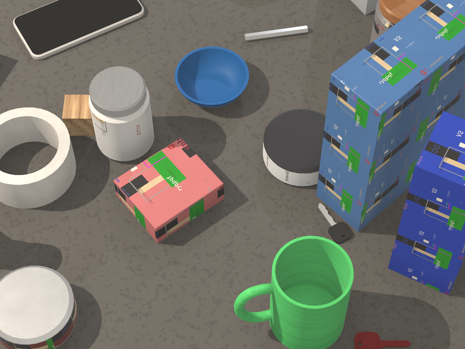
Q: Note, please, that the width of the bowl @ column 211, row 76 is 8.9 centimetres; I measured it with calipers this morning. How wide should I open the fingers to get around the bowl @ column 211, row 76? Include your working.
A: Actual size = 8.9 cm (given)
So the width is 8.9 cm.
